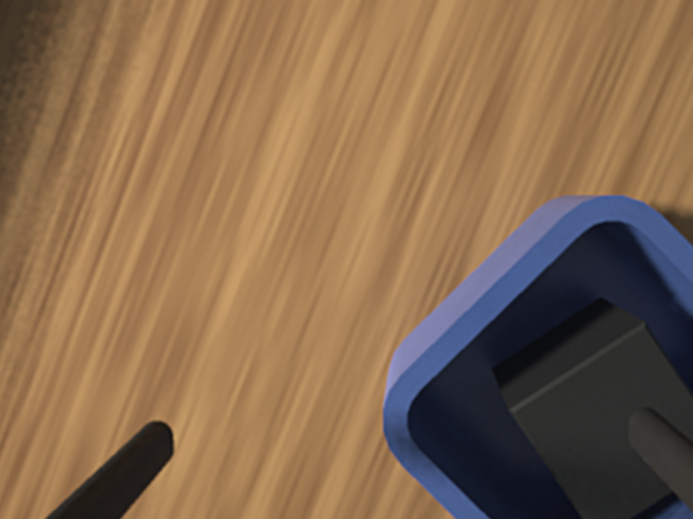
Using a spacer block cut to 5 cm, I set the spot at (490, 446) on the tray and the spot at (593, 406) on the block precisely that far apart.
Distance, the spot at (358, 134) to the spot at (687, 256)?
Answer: approx. 10 cm
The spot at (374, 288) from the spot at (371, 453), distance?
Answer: approx. 5 cm
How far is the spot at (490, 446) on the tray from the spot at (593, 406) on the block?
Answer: 5 cm
